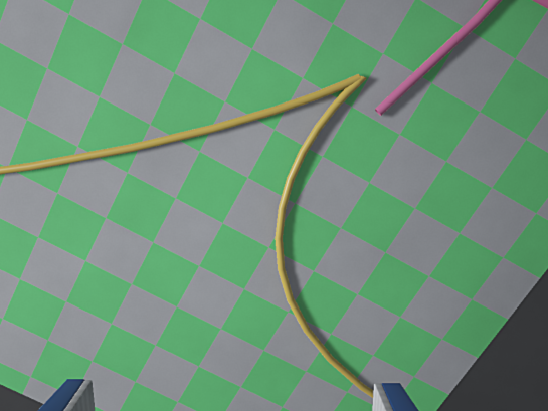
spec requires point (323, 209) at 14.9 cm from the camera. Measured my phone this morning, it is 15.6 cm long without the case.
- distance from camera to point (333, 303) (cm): 28.1
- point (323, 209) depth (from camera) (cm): 26.5
